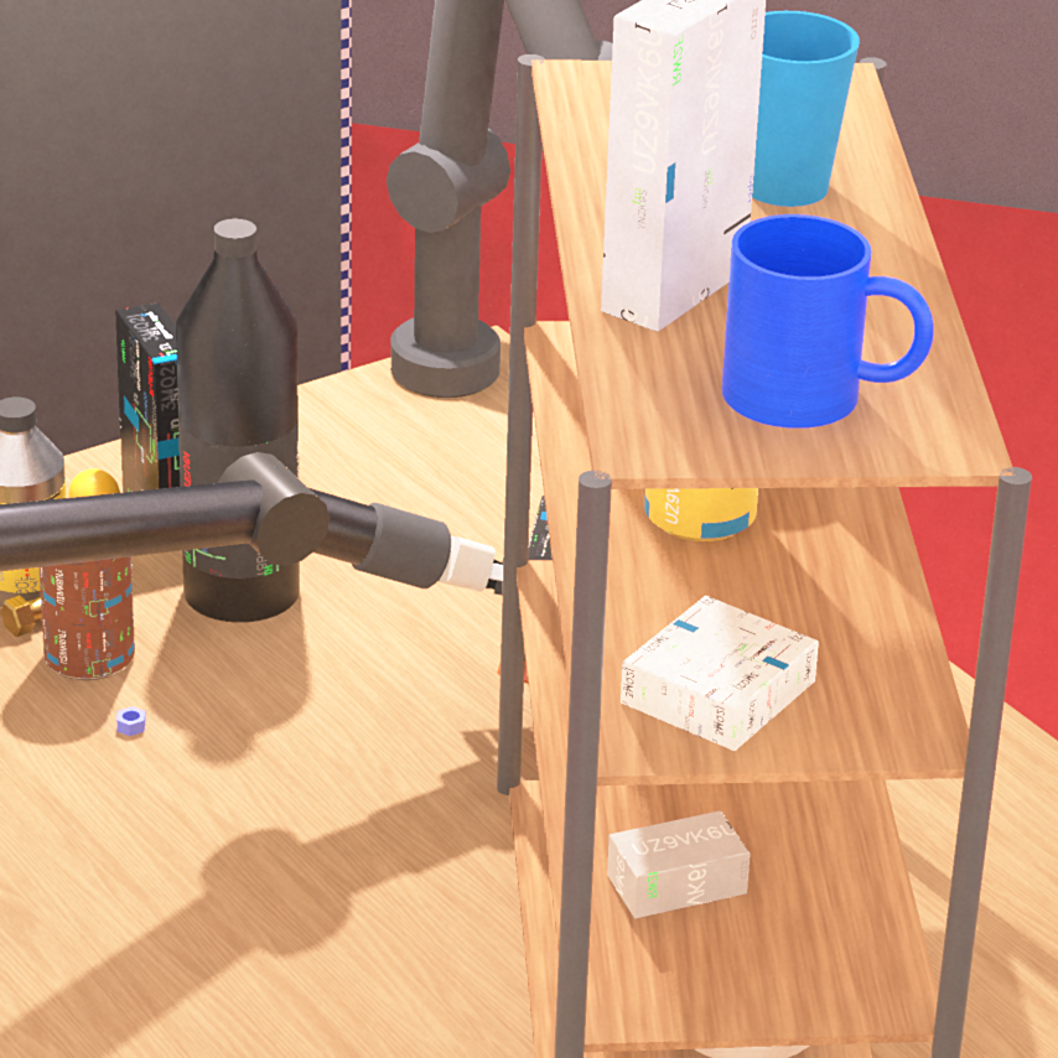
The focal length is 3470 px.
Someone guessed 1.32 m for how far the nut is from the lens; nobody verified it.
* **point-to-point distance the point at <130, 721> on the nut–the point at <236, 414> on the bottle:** 0.23 m
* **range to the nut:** 2.49 m
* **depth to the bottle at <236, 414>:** 2.52 m
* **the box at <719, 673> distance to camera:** 1.89 m
